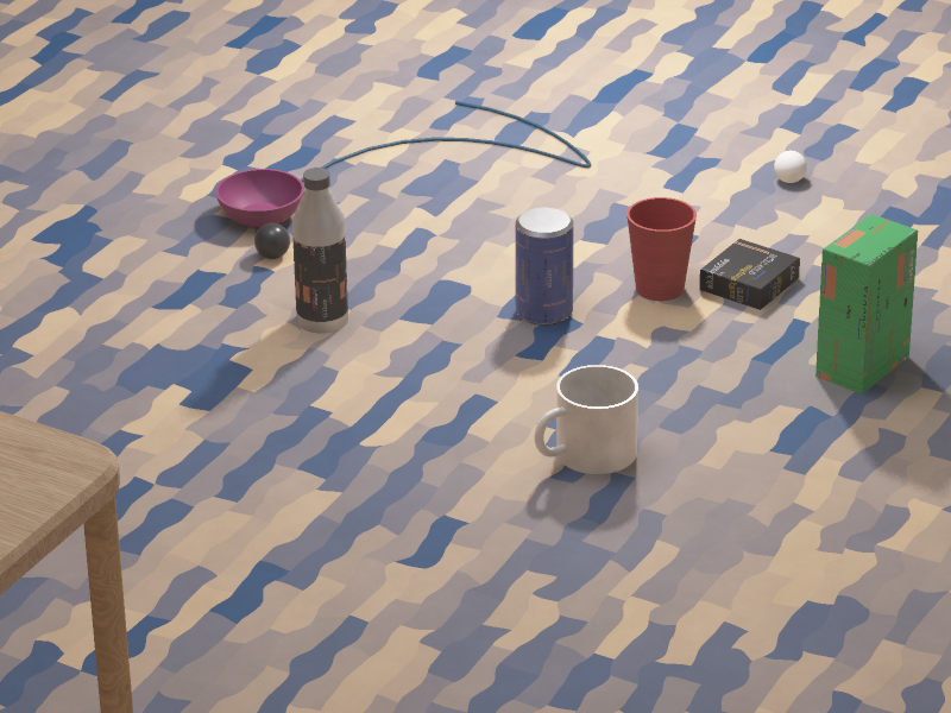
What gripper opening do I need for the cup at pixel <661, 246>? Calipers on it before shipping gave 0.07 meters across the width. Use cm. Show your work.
True span ≈ 7.0 cm (from the question)
So the width is 7.0 cm.
